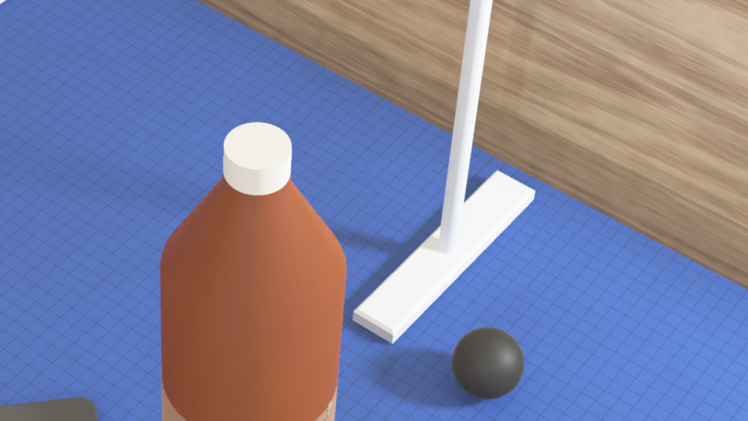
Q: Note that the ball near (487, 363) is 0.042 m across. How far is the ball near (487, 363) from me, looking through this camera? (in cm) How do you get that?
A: Physical span = 4.2 cm (from the question)
Opposite edges: (462, 337), (513, 388)
Span in the image = sqrt((513 - 462)^2 + (388 - 337)^2) = 72 px
Focal length ≈ 1940 px
Depth = focal length * physical span / span in the image = 1940 * 4.2 / 72 = 113.2 cm
